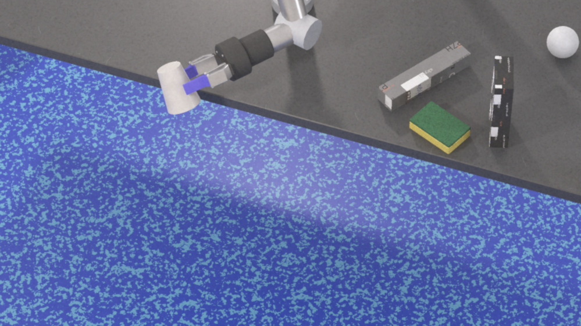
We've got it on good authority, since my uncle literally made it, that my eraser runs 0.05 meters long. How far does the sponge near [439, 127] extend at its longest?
0.11 meters
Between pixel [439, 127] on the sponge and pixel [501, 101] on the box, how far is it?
0.16 meters
